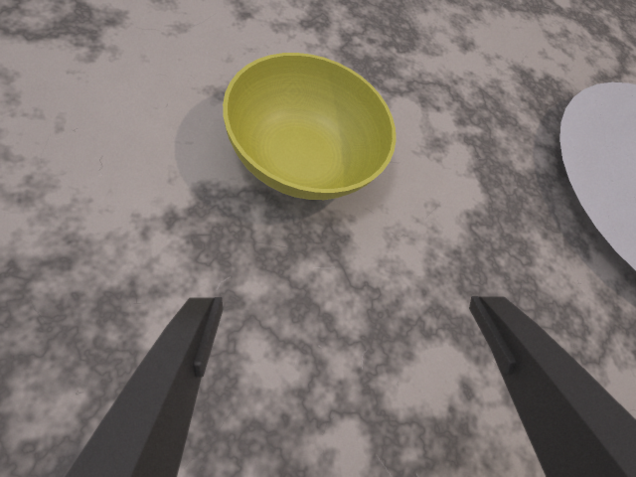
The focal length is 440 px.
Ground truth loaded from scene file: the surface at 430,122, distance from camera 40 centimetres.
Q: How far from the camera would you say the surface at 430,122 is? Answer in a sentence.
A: The depth is 40 centimetres.
